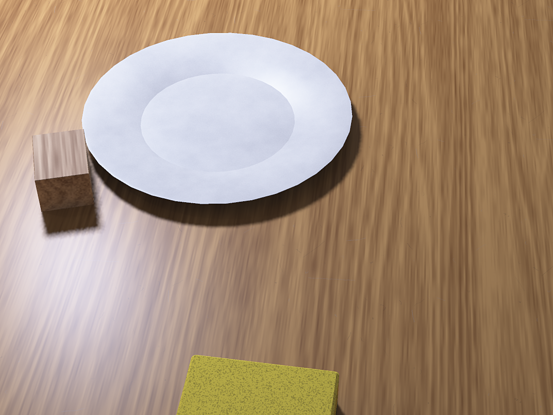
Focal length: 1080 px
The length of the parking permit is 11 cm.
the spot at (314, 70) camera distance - 106 cm
